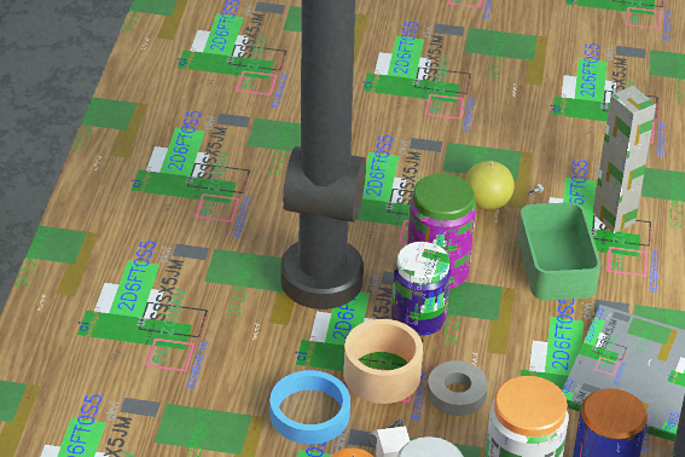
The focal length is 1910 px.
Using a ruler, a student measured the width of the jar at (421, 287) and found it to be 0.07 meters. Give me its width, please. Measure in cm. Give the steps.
True size = 7.0 cm (as stated)
There's nothing to calculate: the width is 7.0 cm.
